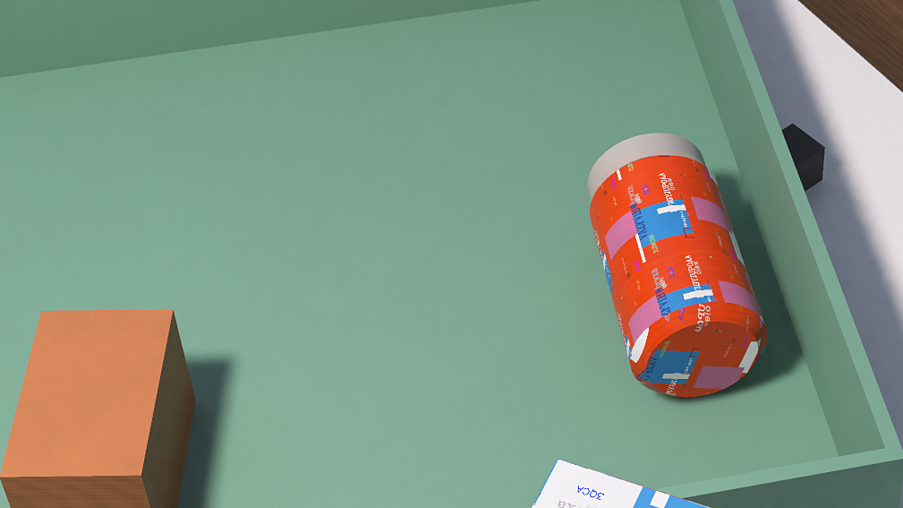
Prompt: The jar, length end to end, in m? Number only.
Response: 0.128

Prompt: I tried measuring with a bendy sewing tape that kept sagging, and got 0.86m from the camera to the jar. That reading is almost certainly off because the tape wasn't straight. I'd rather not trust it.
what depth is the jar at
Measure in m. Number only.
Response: 0.923

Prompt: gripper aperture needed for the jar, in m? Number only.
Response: 0.062

